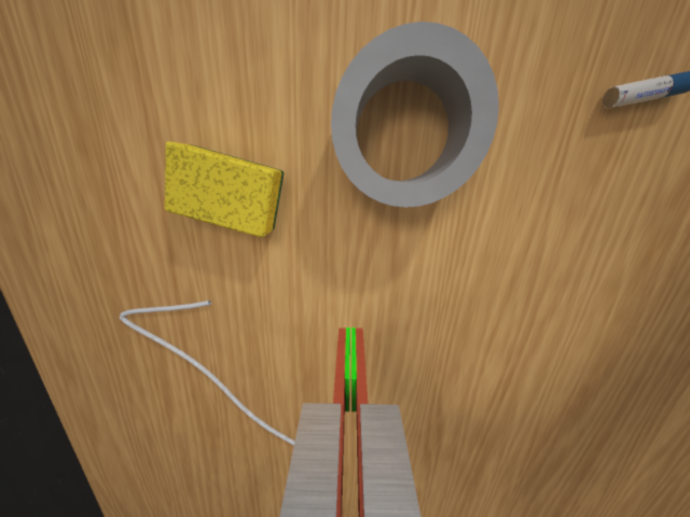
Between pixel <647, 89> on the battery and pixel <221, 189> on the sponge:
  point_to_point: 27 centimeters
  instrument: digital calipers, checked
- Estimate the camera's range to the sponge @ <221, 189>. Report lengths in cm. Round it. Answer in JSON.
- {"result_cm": 17}
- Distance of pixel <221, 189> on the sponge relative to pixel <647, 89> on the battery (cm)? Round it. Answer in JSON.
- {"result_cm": 27}
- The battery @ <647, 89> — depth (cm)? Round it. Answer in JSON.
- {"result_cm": 15}
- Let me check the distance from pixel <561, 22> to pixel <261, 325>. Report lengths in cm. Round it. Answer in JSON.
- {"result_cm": 31}
